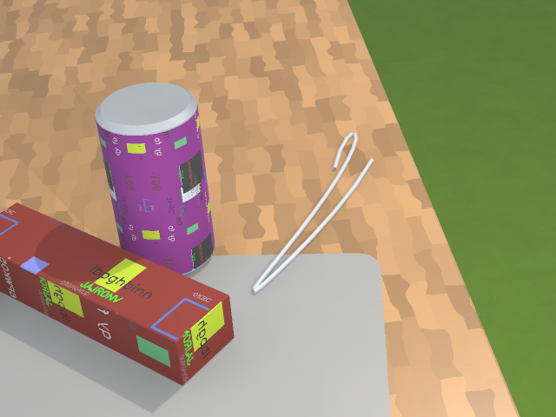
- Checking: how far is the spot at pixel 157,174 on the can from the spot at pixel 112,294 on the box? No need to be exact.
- The 3D distance between the spot at pixel 157,174 on the can and the spot at pixel 112,294 on the box comes to 8 centimetres.
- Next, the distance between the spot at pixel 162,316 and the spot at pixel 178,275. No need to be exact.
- The Euclidean distance from the spot at pixel 162,316 to the spot at pixel 178,275 measures 4 centimetres.
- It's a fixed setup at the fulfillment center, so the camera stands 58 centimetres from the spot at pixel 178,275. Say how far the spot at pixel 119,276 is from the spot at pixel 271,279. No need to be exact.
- The 3D distance between the spot at pixel 119,276 and the spot at pixel 271,279 comes to 10 centimetres.
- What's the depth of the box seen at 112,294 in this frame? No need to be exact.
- The distance between the lens and the box seen at 112,294 is 57 centimetres.
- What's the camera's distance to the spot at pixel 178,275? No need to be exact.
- The spot at pixel 178,275 is at a depth of 58 centimetres.
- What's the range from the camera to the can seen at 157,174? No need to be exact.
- Measured from the camera, the can seen at 157,174 is 58 centimetres away.
